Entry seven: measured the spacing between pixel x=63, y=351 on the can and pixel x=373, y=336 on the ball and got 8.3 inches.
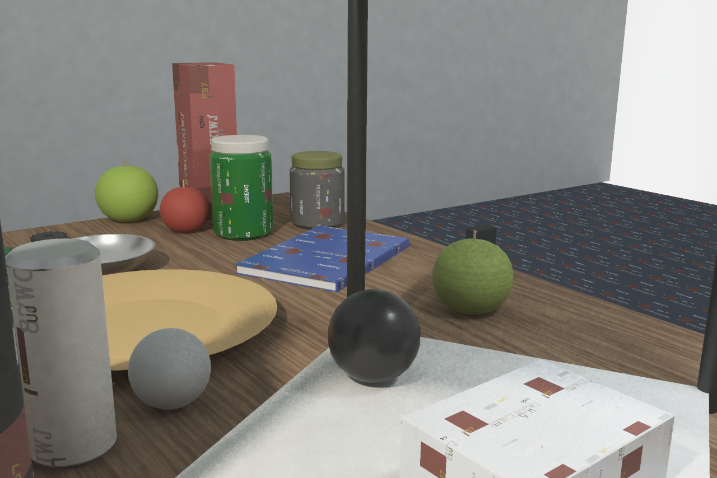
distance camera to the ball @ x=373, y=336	21.3 inches
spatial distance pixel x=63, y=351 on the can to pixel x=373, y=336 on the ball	8.3 inches
